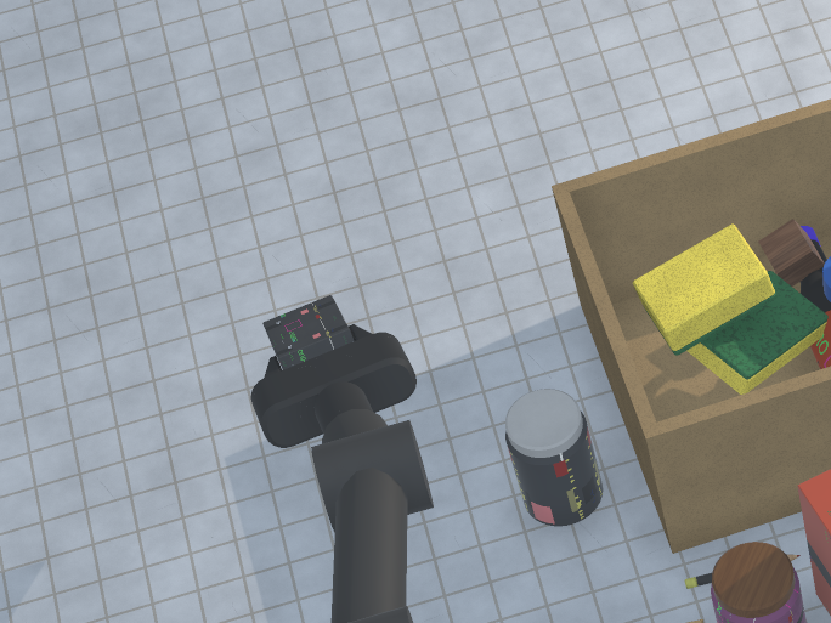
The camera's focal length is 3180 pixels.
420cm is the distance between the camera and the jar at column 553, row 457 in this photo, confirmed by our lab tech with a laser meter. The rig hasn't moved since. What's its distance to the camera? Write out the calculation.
Distance = 420.0 cm (as stated)
Answer: 420.0 cm
